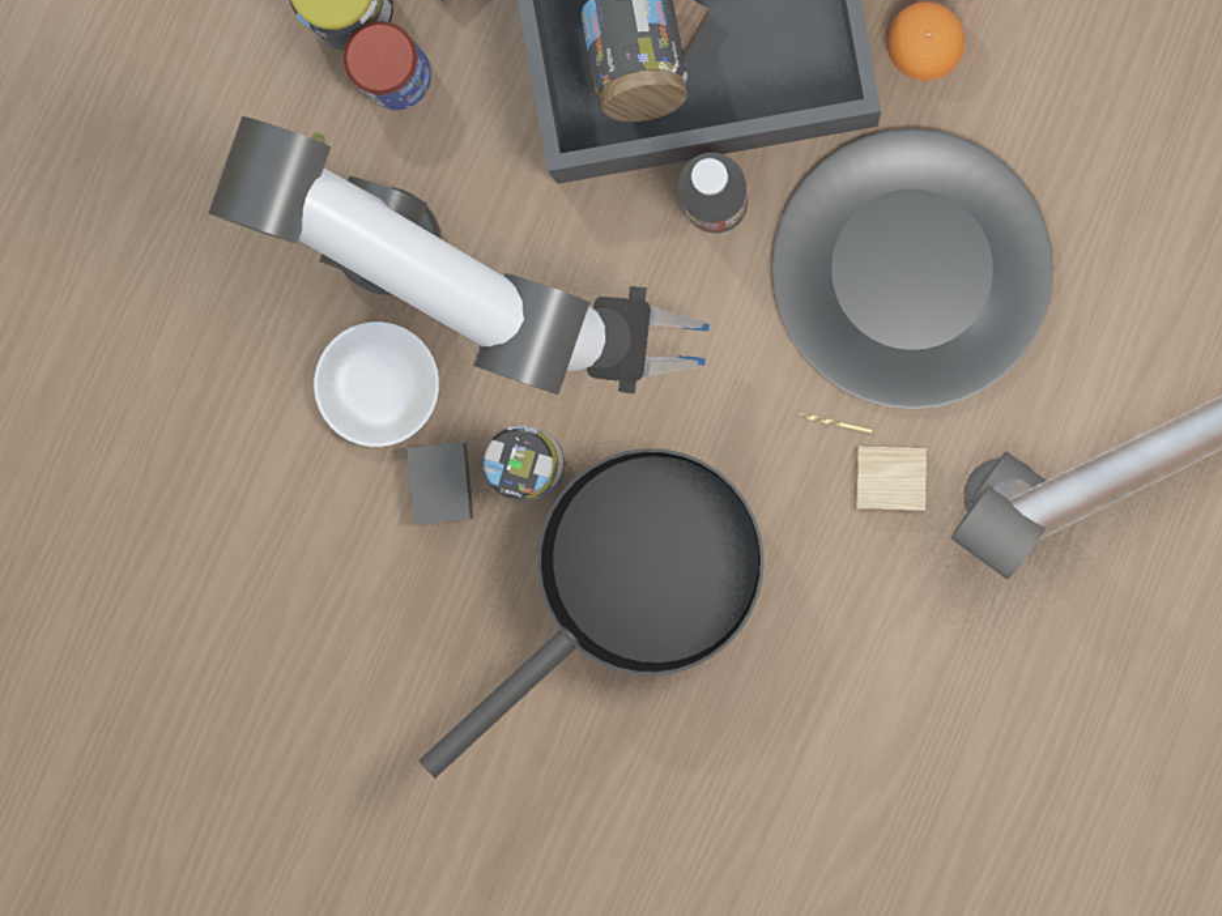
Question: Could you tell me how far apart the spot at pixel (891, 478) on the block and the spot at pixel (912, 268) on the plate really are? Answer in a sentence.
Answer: It comes to 20 cm.

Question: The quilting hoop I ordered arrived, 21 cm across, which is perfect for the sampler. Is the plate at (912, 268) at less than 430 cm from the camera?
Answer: Yes

